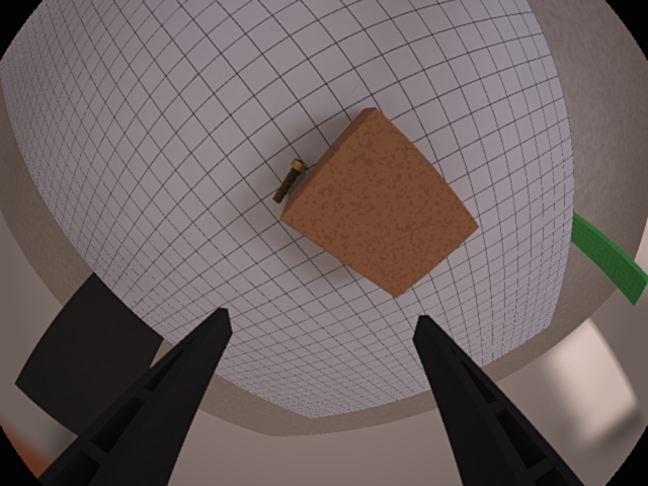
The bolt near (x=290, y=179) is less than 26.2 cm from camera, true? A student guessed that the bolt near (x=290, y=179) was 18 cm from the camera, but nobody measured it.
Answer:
Yes.
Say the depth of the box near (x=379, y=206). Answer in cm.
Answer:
14.5
